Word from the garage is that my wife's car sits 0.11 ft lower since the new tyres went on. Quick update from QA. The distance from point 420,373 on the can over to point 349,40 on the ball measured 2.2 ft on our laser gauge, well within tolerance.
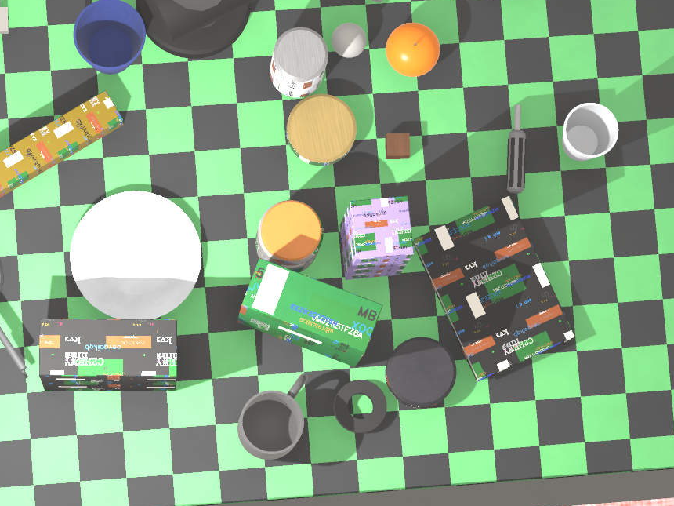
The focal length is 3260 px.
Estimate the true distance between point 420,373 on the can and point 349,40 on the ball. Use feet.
2.2 ft
